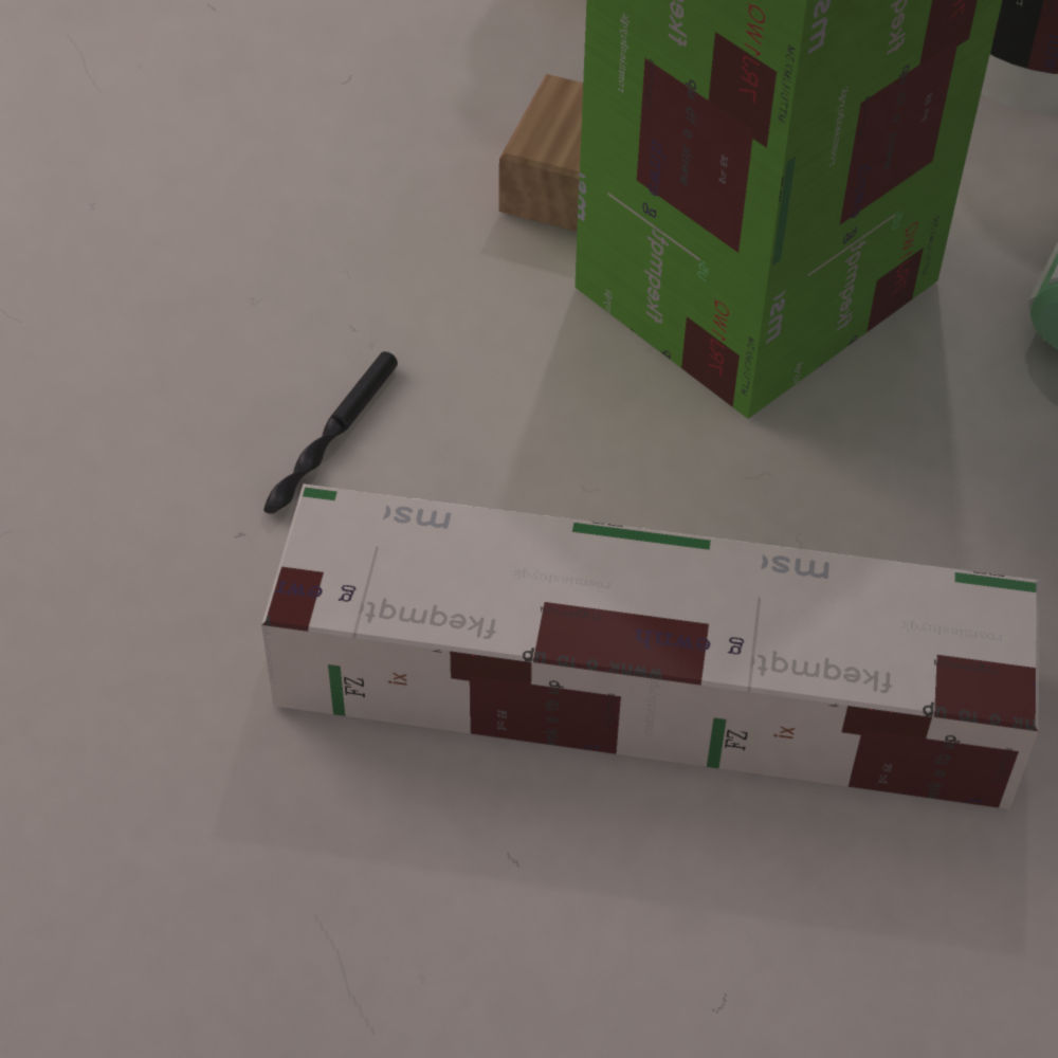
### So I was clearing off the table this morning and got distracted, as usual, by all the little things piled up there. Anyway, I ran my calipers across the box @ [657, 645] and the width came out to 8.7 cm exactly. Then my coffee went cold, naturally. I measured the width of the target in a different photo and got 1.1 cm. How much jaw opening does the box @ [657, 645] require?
8.7 cm

